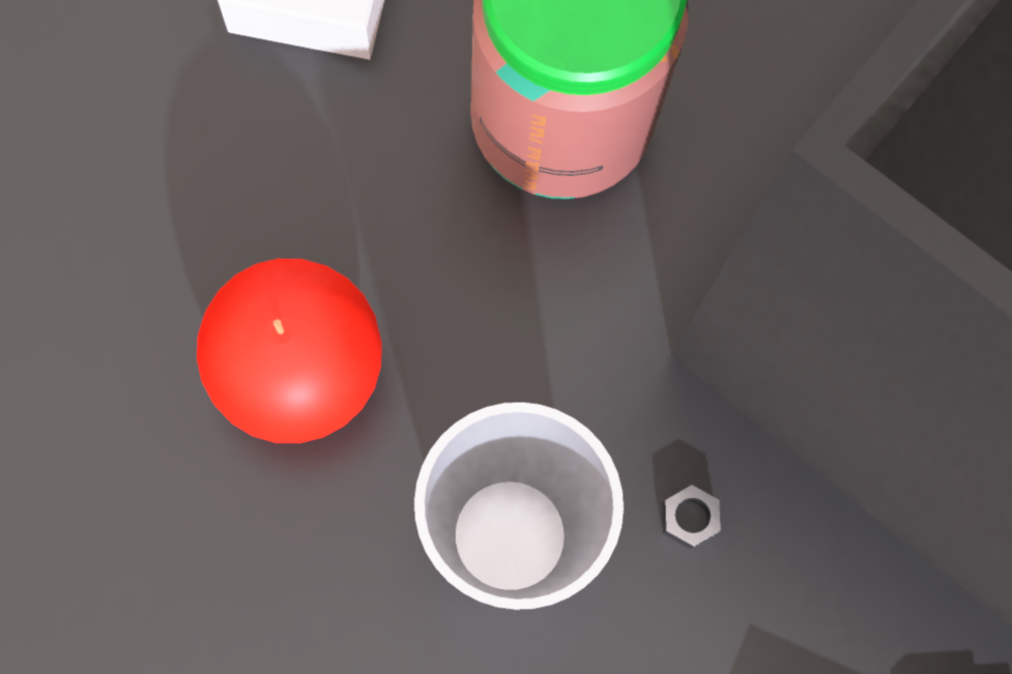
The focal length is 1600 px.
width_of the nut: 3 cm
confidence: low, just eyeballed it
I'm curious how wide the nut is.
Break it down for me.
Distance ≈ 57.6 cm
Endpoints: (663, 533), (718, 500)
Size in pixels = sqrt((718 - 663)^2 + (533 - 500)^2) = 64 px
Actual size = distance * size in pixels / focal length = 57.6 * 64 / 1600 = 2.3 cm
